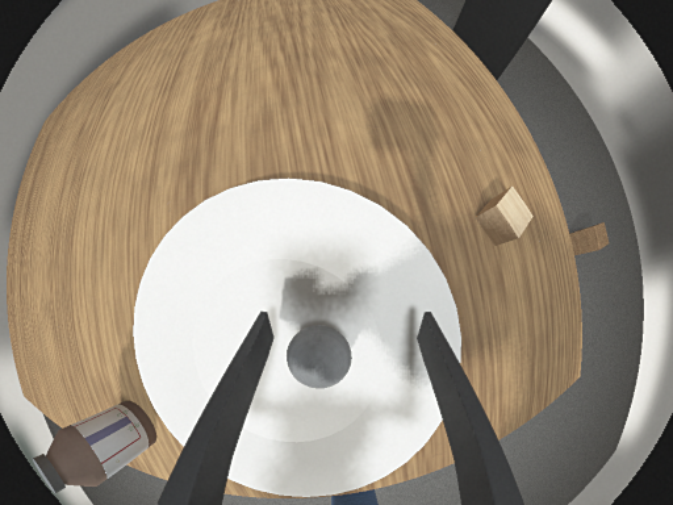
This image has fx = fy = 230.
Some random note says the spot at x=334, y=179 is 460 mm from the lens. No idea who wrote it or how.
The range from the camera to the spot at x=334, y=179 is 176 mm.
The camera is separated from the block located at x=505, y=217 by 142 mm.
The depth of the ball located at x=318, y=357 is 113 mm.
